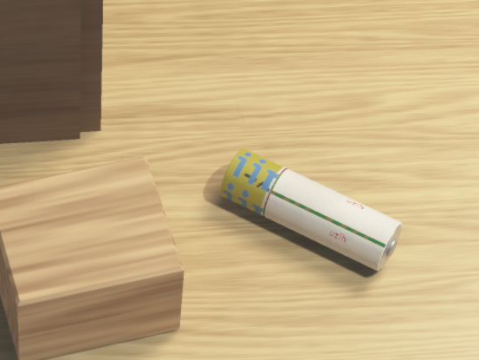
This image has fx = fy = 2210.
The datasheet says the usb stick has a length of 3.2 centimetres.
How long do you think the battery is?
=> 7.2 centimetres
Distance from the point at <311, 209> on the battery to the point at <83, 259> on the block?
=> 10 centimetres
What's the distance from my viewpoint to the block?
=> 81.4 centimetres
